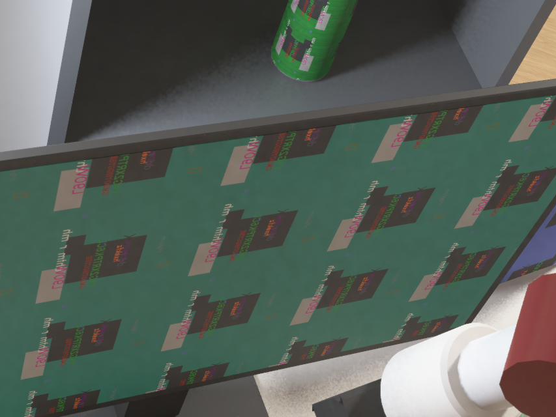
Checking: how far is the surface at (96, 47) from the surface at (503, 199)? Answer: 13.9 in
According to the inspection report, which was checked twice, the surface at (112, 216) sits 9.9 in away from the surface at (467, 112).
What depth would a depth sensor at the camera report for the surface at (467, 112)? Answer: 35.6 in
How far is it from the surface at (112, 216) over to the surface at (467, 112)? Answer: 9.9 in
